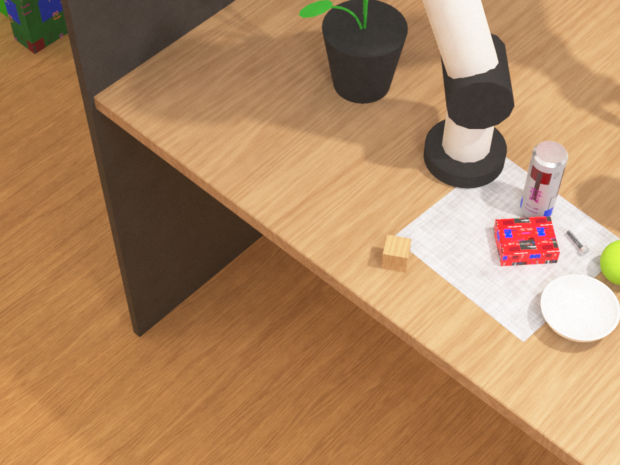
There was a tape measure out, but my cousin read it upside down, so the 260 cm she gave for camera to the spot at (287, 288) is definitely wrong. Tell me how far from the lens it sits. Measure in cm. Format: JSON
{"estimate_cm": 261}

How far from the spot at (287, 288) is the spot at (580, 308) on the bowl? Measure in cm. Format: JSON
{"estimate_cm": 104}

